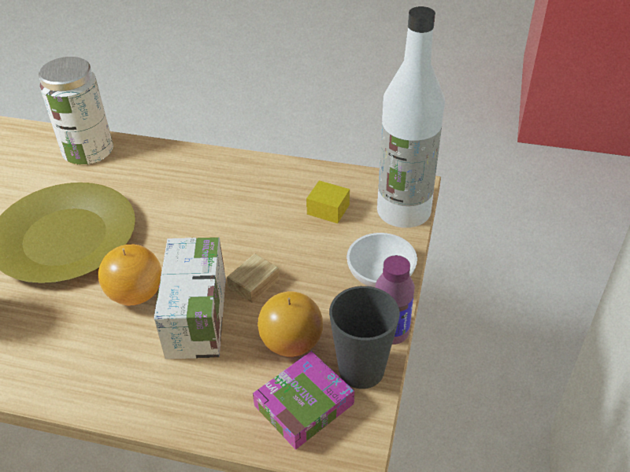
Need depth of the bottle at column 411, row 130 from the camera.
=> approximately 89.5 centimeters
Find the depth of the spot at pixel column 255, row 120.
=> approximately 225.2 centimeters
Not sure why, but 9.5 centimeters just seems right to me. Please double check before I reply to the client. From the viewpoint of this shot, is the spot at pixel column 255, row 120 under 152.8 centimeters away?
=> no
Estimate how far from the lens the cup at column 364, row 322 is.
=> approximately 82.7 centimeters
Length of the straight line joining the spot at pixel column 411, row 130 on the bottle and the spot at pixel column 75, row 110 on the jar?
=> approximately 48.7 centimeters
